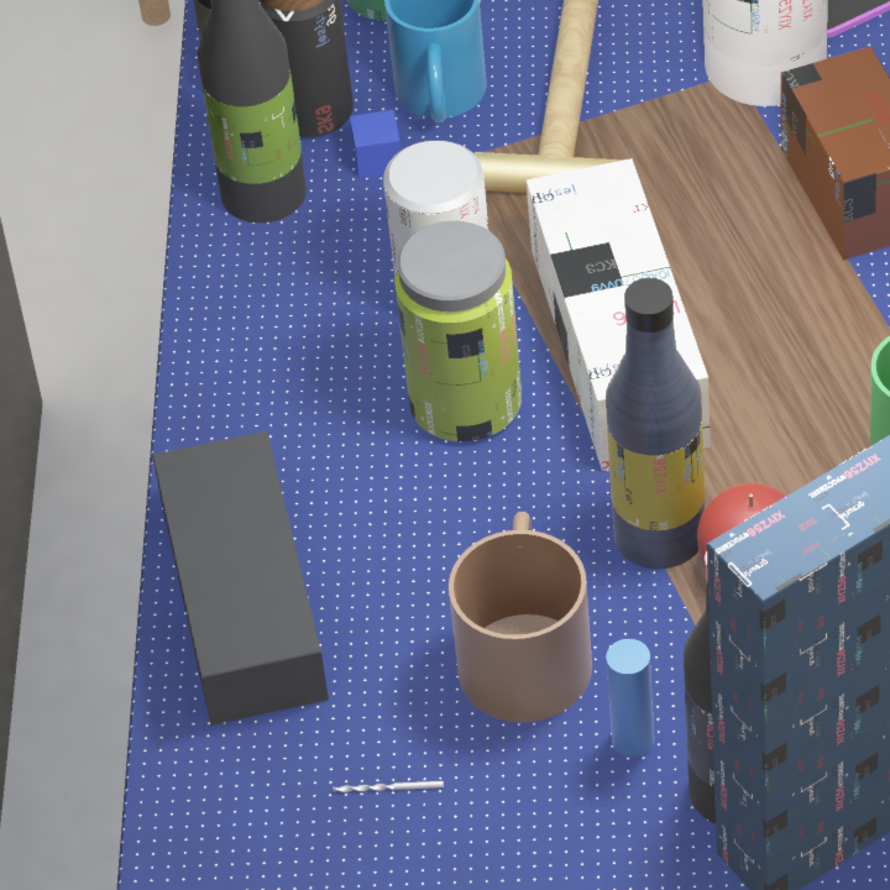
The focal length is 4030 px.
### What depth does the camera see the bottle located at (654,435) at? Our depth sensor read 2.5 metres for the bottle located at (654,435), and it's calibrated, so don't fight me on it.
Based on your figure, 2.5 metres.

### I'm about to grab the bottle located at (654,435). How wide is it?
0.06 metres

